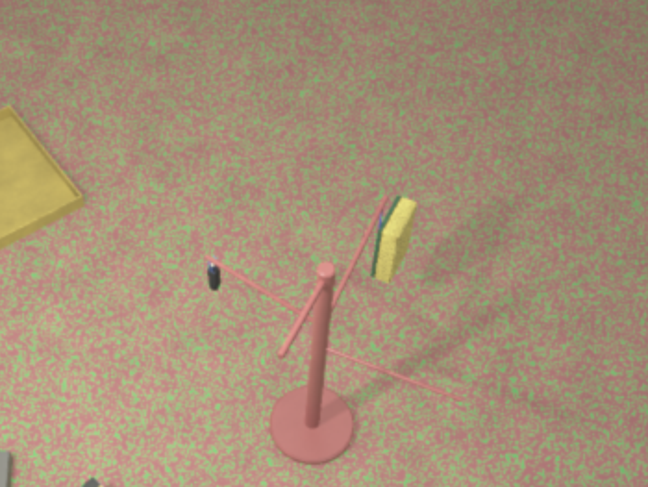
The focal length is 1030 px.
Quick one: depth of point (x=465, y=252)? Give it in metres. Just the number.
1.51
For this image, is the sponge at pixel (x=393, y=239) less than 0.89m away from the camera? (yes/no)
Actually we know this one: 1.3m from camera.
No
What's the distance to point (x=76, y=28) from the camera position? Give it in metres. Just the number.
1.81
